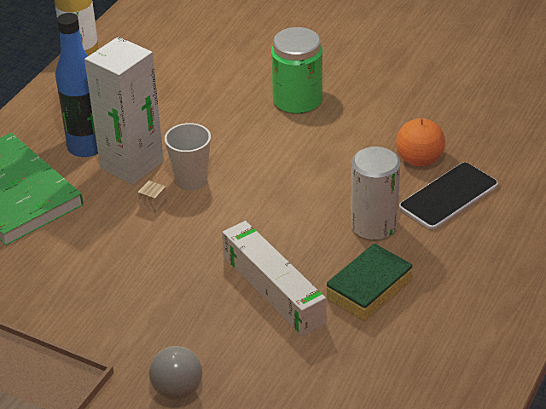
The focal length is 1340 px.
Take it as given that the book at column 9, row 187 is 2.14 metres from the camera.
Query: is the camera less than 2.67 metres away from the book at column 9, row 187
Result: yes
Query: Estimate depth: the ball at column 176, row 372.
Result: 1.78 metres.
